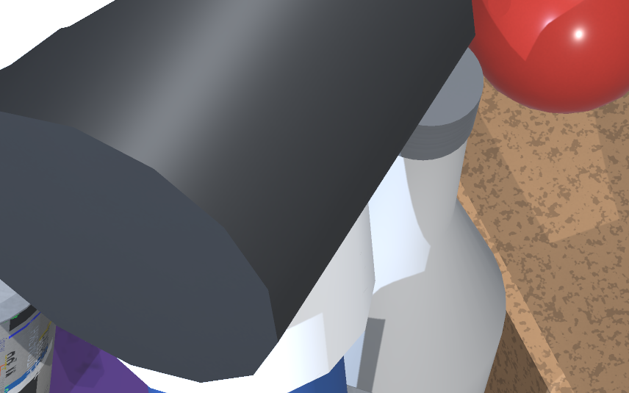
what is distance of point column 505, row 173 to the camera 1.354 m, roughly.
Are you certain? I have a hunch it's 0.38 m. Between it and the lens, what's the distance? It's roughly 1.354 m from the lens.
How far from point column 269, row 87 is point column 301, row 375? That's roughly 0.098 m.
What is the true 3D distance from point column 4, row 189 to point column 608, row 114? Just about 0.561 m.
